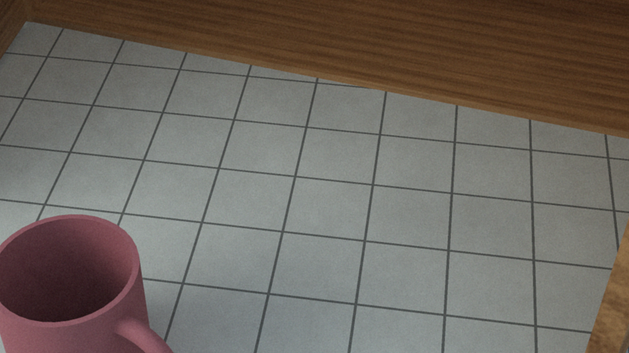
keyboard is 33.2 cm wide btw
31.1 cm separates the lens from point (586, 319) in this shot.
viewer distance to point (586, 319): 31.1 cm
